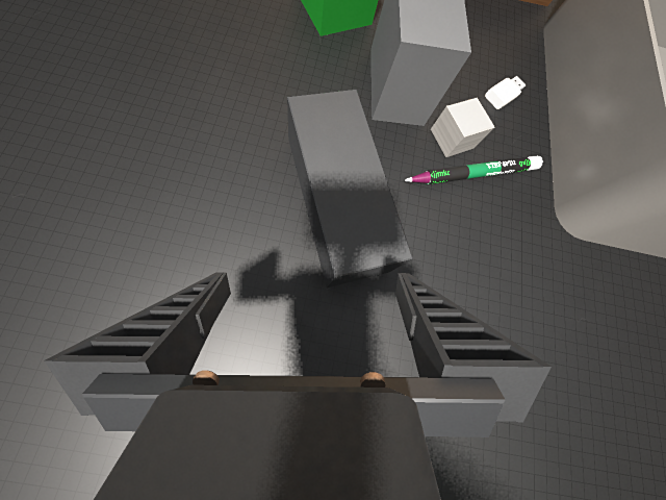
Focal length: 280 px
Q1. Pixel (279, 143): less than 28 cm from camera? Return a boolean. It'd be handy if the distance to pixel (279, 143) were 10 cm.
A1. True

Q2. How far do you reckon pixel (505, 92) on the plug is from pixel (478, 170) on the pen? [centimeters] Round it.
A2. 9

